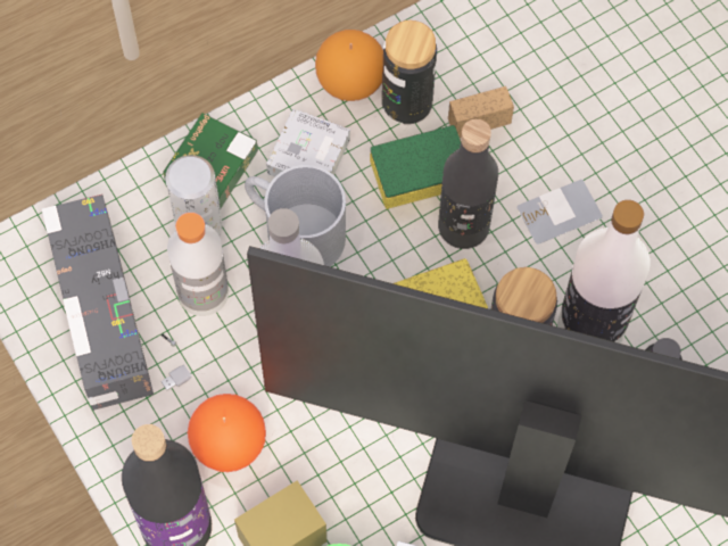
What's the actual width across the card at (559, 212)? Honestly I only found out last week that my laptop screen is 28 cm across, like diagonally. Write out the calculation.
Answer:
Depth ≈ 209.3 cm
Endpoints: (551, 191), (567, 231)
Size in pixels = √((567 - 551)² + (231 - 191)²) = 43 px
Focal length ≈ 1820 px
Actual size = depth × size in pixels / focal length = 209.3 × 43 / 1820 = 4.9 cm
